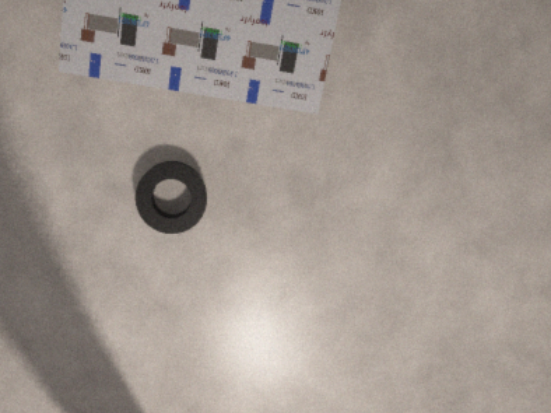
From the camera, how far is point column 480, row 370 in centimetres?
44.8 cm
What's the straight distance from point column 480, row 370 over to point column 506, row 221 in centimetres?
14.5 cm
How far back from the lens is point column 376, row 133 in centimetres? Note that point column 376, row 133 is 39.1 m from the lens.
About 39.1 cm, going by the photo. Is 39.1 m a typo?
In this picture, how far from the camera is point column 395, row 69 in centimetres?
38.5 cm
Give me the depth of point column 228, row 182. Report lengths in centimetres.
37.8 cm
